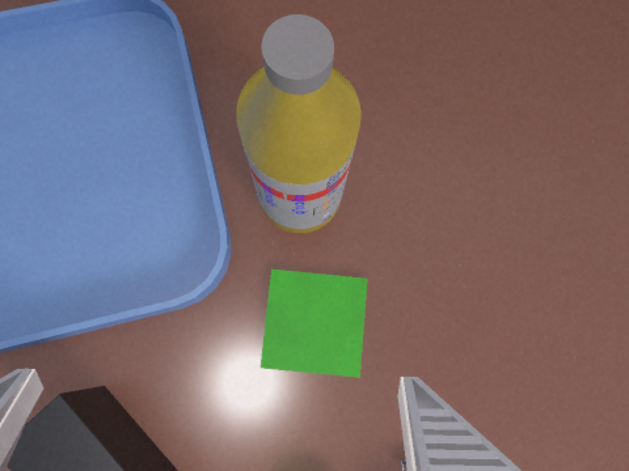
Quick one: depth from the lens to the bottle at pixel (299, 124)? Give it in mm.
247
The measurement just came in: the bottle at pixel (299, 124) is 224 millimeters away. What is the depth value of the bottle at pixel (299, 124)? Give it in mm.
224
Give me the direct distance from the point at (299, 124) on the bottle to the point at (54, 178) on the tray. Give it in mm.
234
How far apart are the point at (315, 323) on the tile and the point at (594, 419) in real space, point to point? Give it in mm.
199
